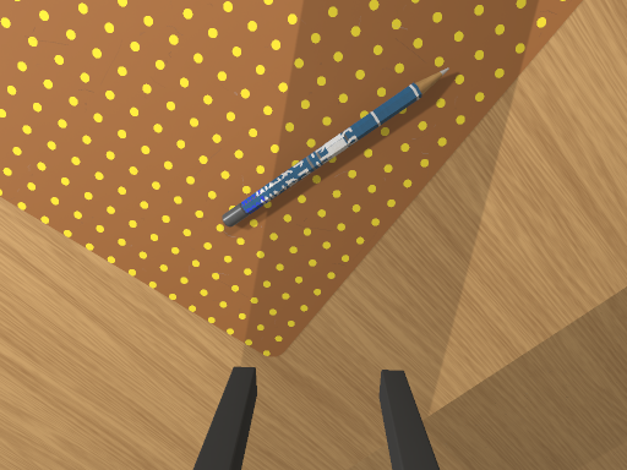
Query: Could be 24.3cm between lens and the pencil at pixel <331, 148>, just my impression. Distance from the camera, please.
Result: 20.1cm
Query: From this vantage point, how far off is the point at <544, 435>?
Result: 143cm
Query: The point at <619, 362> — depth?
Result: 131.9cm
